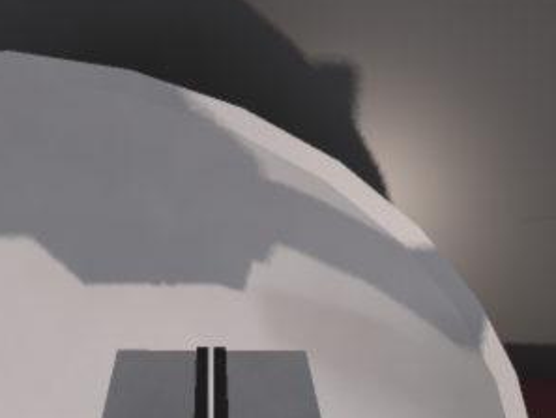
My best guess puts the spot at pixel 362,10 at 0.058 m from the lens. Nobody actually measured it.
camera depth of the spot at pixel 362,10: 0.121 m
